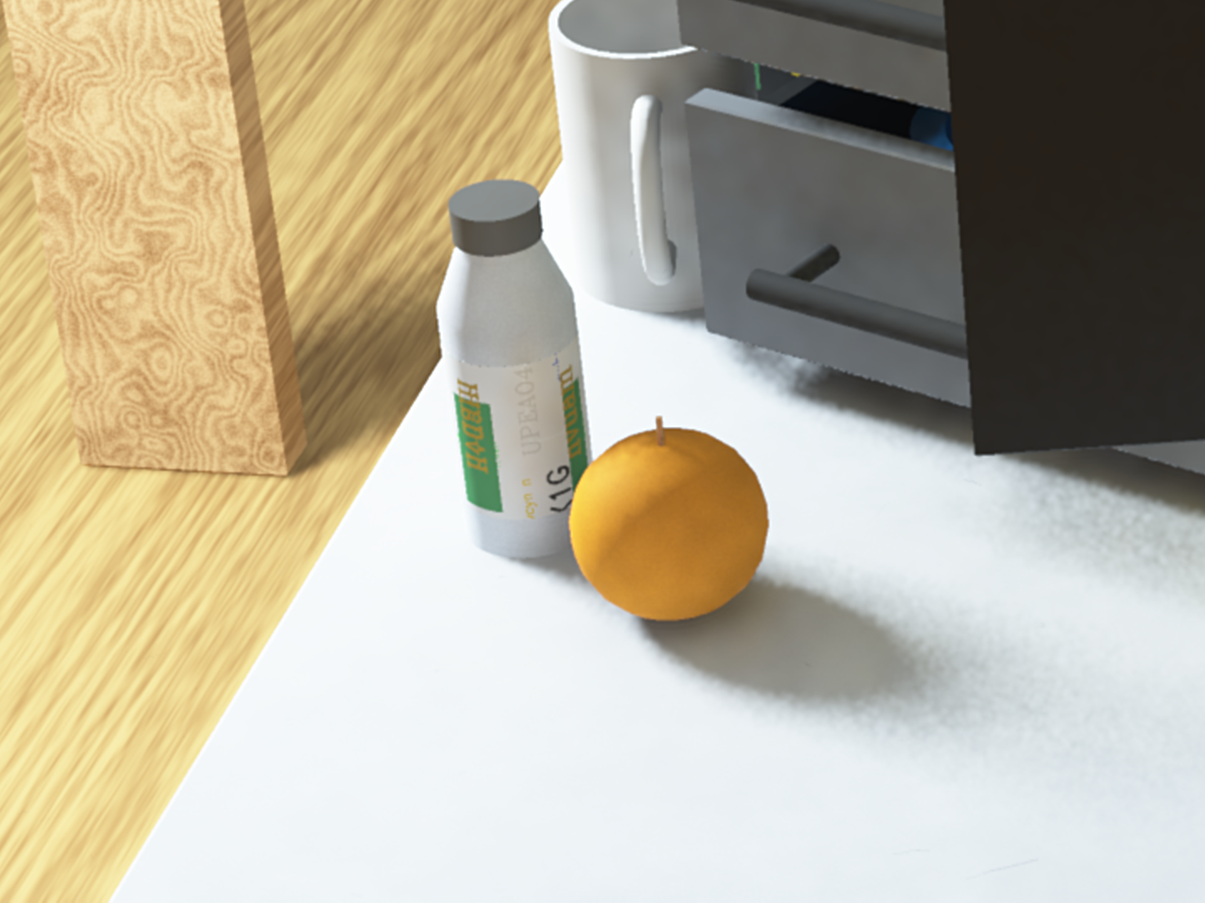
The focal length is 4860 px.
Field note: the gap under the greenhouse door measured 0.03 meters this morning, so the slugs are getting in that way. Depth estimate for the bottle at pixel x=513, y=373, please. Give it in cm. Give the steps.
True span ≈ 12.9 cm
Endpoints: (492, 181), (534, 556)
Span in the image = sqrt((534 - 492)^2 + (556 - 181)^2) = 377 px
Distance from the camera = focal length * true span / span in the image = 4860 * 12.9 / 377 = 166.3 cm
